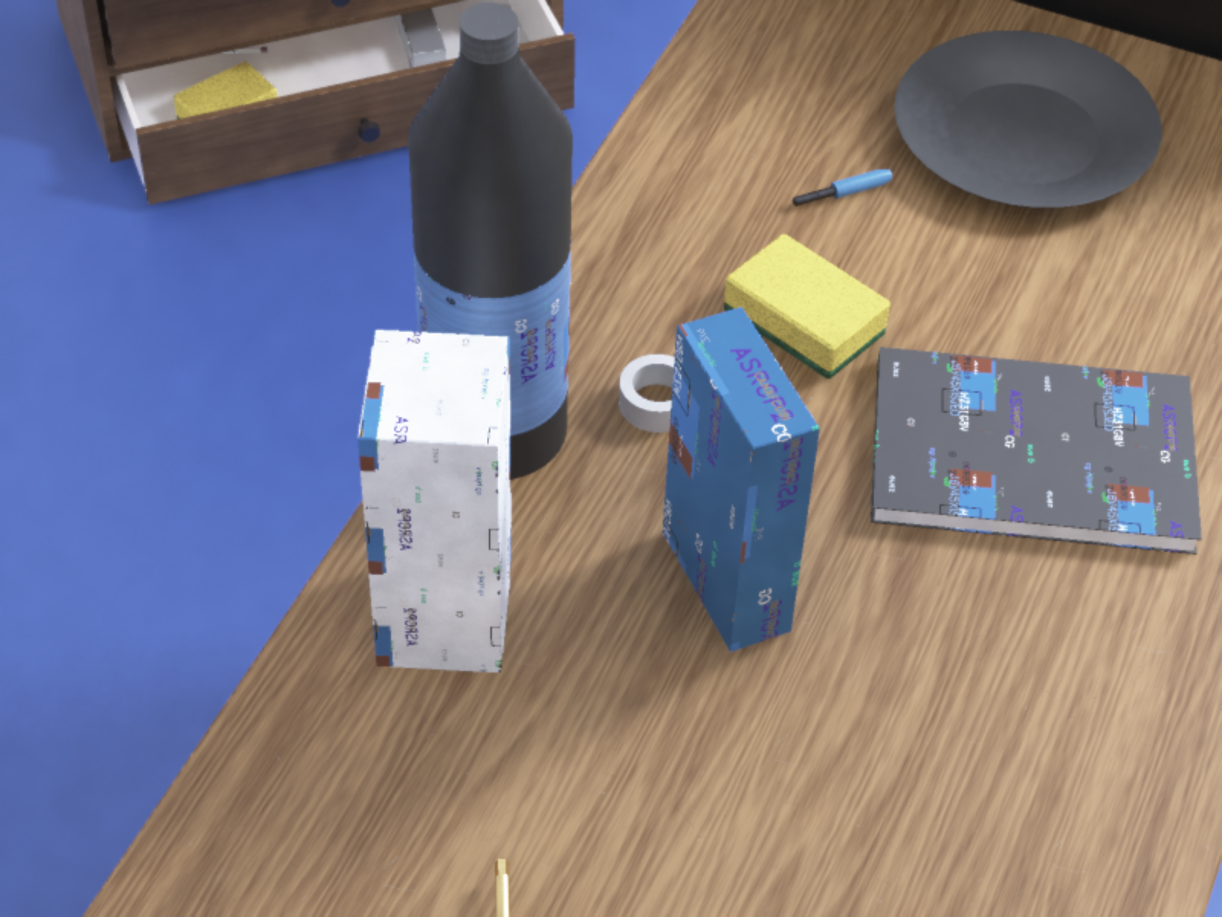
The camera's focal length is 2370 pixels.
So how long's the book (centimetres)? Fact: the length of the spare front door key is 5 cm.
19 cm, roughly.
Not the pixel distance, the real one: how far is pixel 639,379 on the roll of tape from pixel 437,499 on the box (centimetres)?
About 28 cm apart.
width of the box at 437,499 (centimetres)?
8 cm or so.
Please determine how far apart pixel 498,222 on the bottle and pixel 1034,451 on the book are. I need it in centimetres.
I'd say 38 cm.
